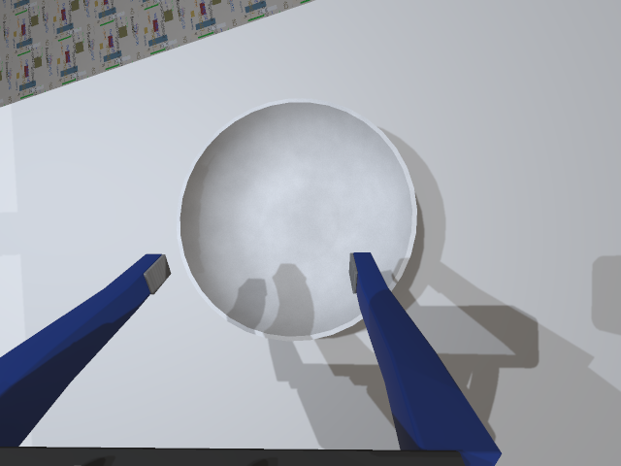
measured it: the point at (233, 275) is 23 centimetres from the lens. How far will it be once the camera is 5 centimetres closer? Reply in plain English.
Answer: That comes to 18 centimetres.
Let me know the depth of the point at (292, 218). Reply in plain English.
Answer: The camera is 24.4 centimetres from the point at (292, 218).
